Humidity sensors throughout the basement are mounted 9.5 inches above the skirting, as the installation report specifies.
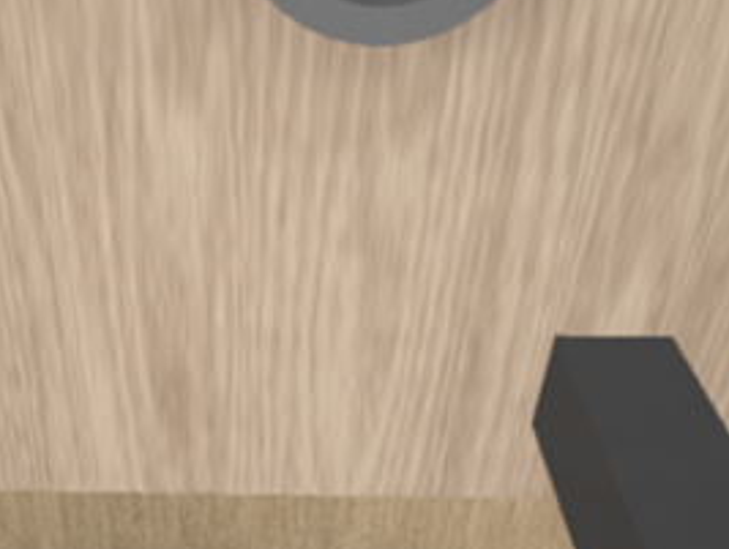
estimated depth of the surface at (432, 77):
12.5 inches
